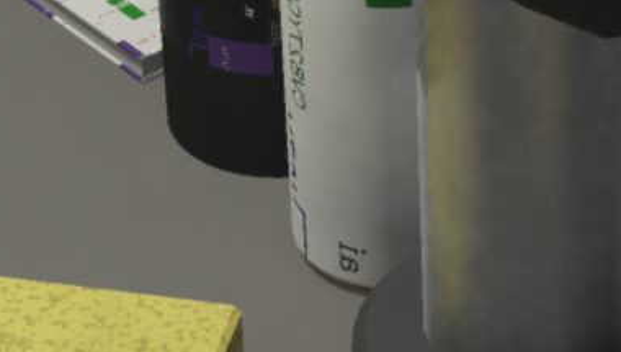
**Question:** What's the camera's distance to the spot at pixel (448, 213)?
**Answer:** 918 mm.

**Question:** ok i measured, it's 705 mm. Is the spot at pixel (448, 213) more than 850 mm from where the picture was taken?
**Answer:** Nope.

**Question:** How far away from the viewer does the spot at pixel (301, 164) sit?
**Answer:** 786 mm.

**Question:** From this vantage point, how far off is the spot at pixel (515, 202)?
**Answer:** 693 mm.

